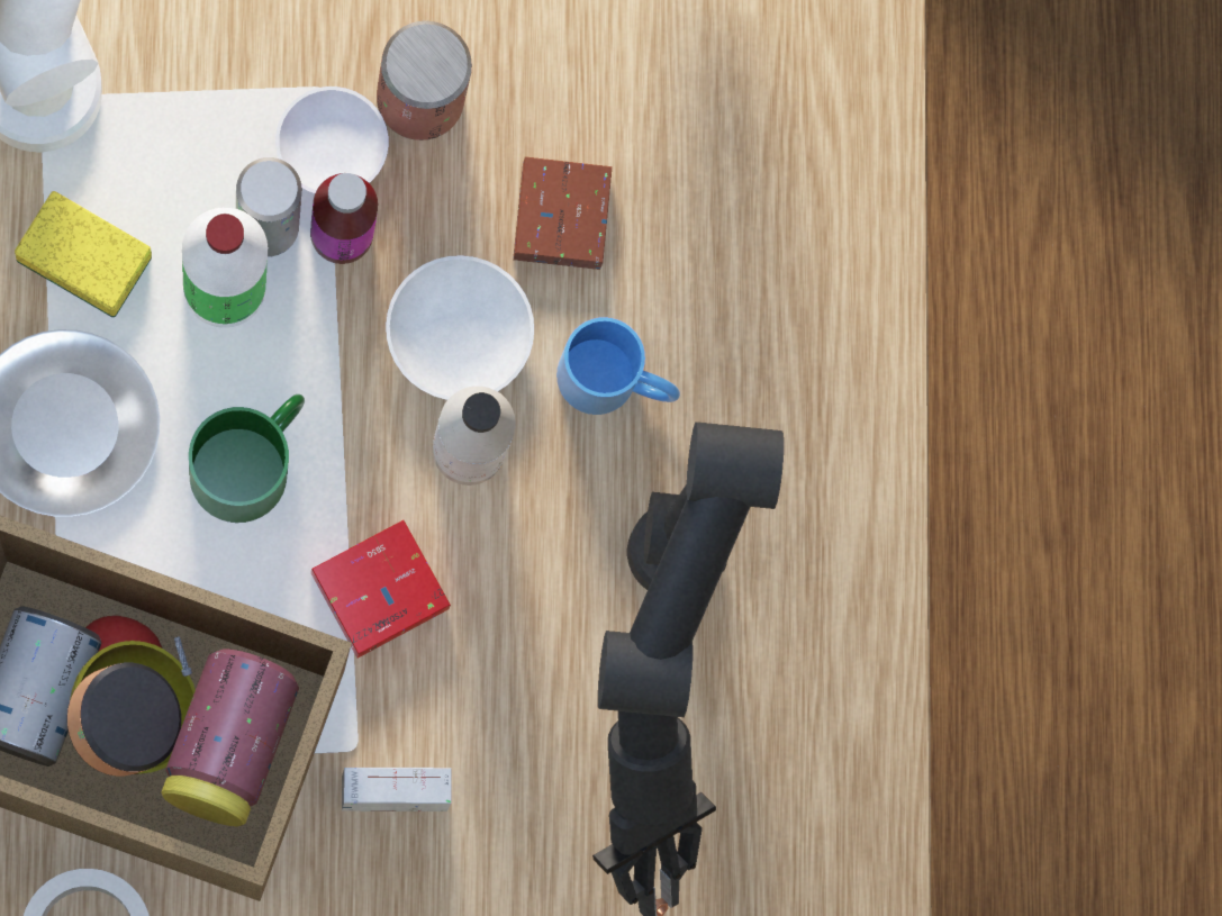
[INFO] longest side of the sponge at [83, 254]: 0.1m
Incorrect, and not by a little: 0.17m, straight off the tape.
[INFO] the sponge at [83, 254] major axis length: 0.17m
